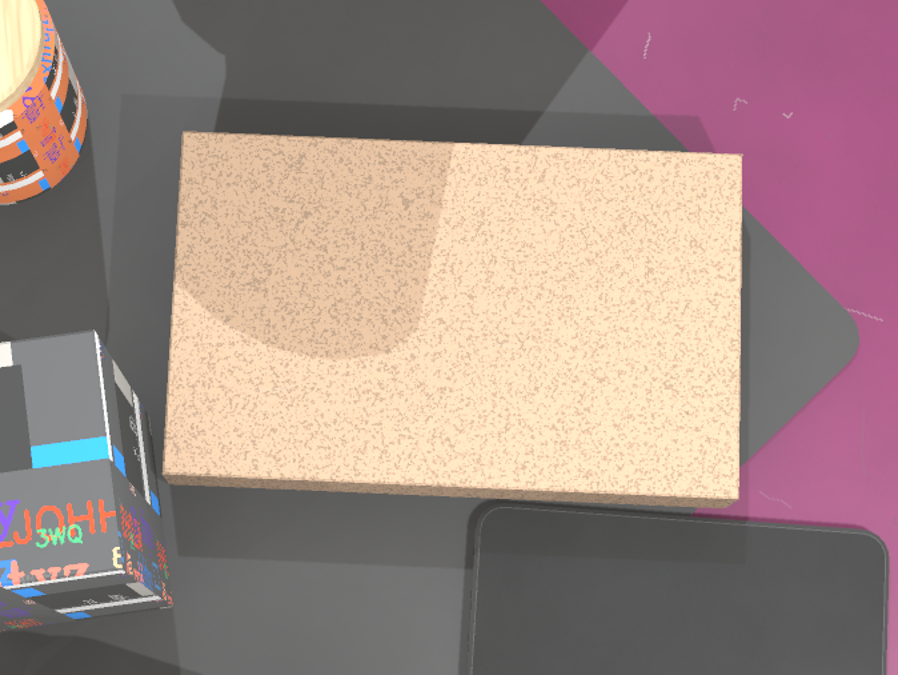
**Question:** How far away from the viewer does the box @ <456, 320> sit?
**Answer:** Around 95.3 cm

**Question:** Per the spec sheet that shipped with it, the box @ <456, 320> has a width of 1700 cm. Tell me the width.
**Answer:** About 13.1 cm, going by the photo. Is 1700 cm a typo?

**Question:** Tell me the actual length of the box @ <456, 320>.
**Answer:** Around 21 cm

